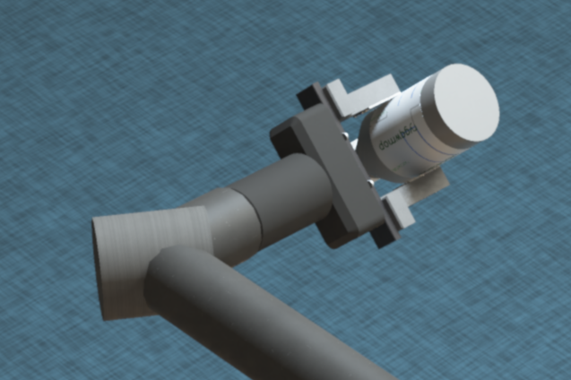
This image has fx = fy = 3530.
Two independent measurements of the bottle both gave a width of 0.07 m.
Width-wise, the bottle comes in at 0.07 m.
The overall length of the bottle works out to 0.13 m.
